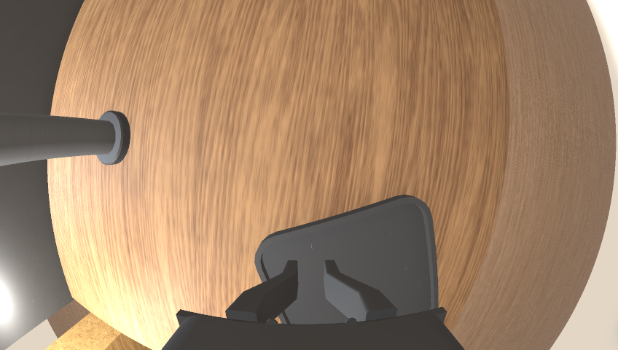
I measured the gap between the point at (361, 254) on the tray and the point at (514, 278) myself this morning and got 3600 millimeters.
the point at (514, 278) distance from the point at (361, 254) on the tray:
3600 millimeters
